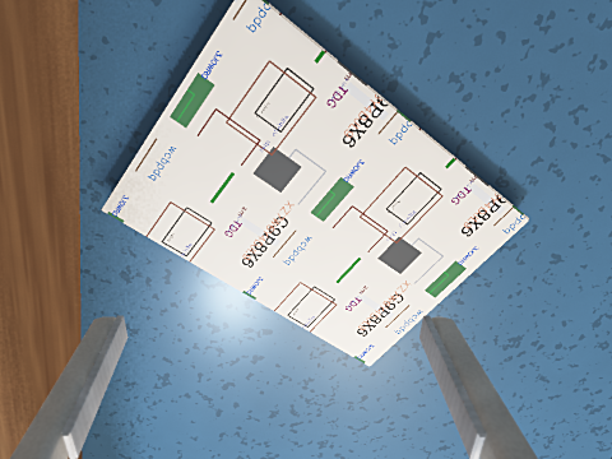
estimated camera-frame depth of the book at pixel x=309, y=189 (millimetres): 244
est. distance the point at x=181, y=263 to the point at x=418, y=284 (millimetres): 142
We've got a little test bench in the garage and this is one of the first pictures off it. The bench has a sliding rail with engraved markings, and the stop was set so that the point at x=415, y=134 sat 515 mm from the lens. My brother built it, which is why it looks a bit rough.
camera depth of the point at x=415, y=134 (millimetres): 515
